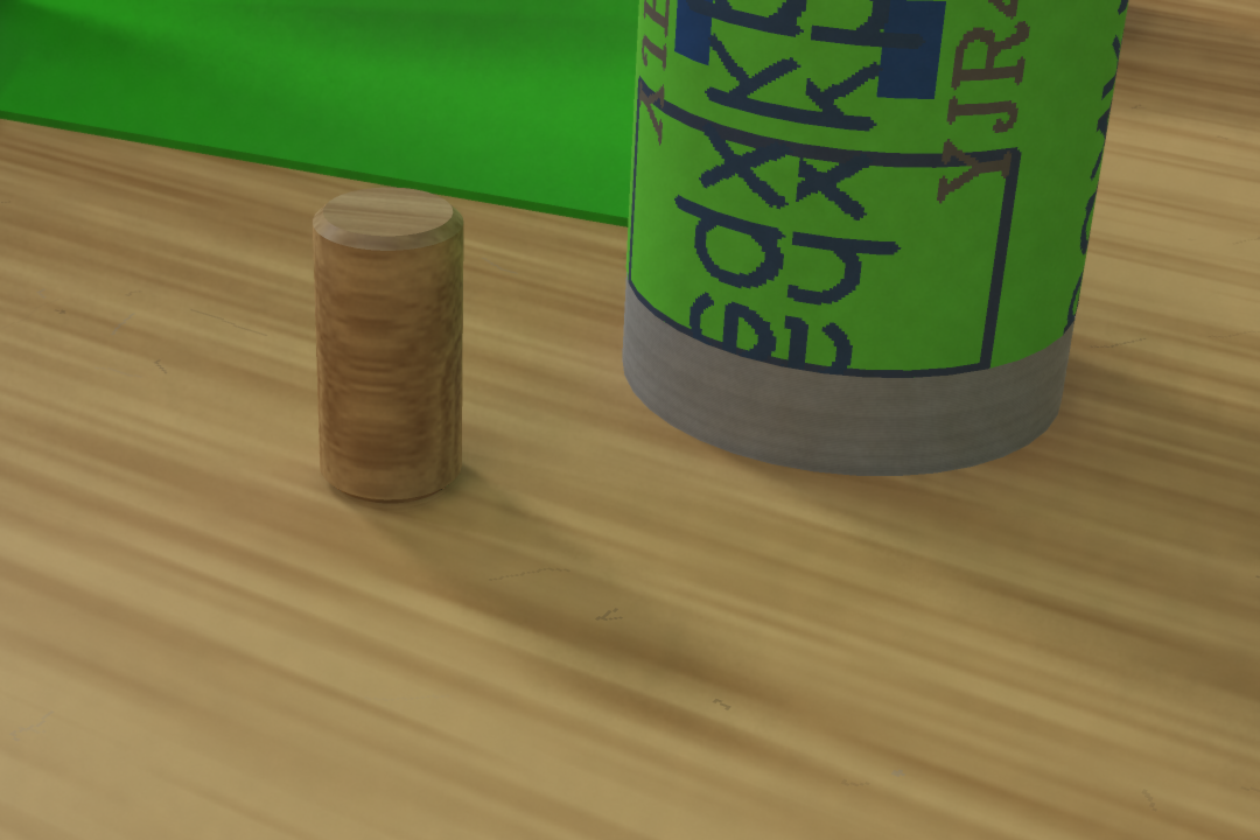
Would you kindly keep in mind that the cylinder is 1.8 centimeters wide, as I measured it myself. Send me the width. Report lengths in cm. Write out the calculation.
Actual size: about 1.8 cm, as given
So the width is 1.8 cm.
